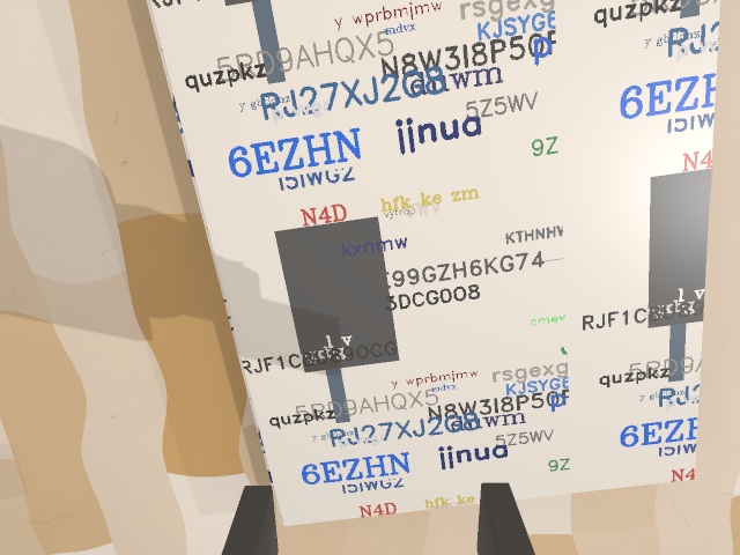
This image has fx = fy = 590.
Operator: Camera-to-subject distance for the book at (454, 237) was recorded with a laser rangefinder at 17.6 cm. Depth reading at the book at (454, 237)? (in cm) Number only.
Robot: 17.6
